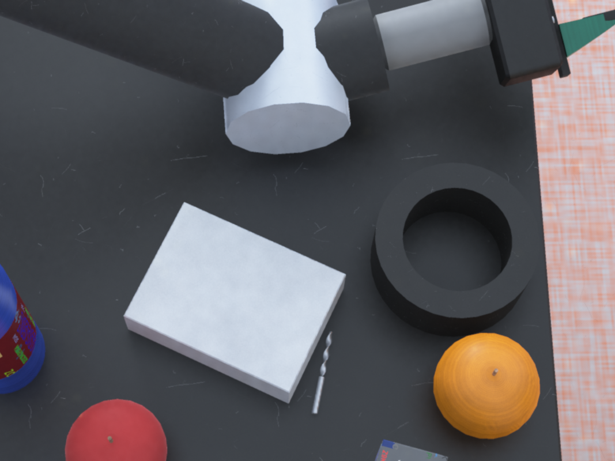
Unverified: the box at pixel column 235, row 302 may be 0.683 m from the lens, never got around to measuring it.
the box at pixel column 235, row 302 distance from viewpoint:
0.941 m.
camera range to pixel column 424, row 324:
0.959 m.
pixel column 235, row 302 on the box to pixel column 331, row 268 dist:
0.071 m.
